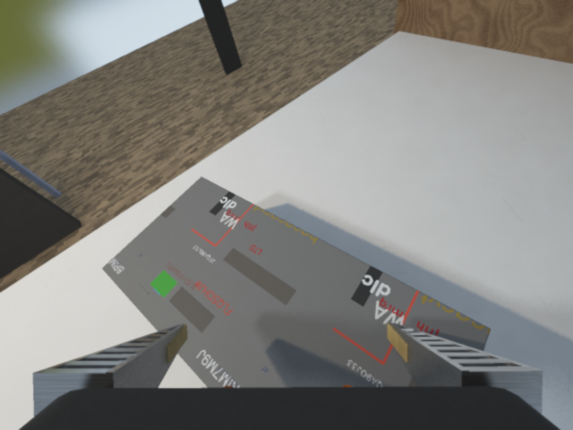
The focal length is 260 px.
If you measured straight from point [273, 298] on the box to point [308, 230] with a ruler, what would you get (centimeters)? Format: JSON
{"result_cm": 12.7}
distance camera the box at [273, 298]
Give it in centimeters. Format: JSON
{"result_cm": 17.1}
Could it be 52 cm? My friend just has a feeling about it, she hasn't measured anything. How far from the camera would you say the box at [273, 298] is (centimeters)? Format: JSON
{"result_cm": 17.1}
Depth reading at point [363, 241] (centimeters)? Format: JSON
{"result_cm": 26.8}
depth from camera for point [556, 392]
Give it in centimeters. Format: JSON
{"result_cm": 17.6}
